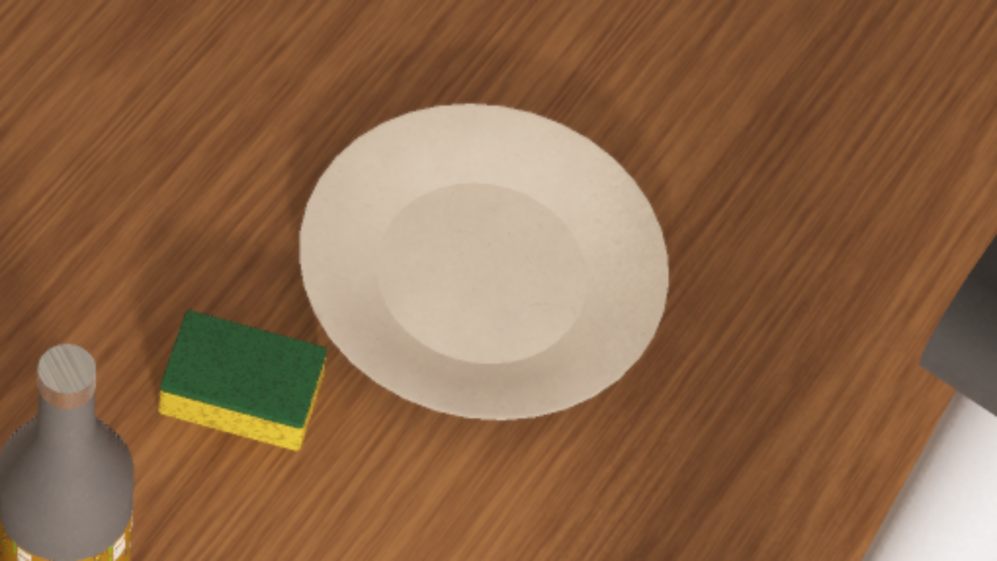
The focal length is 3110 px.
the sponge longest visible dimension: 0.1 meters
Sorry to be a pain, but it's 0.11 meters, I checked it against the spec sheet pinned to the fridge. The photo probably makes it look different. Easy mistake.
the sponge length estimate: 0.11 meters
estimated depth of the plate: 2.37 meters
